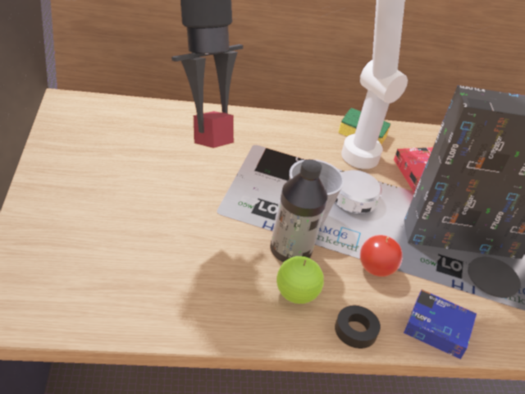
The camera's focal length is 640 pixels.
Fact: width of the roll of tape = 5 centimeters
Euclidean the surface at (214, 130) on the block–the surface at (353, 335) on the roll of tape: 28 centimeters
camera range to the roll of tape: 73 centimeters
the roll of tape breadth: 5 centimeters
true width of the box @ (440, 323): 7 centimeters
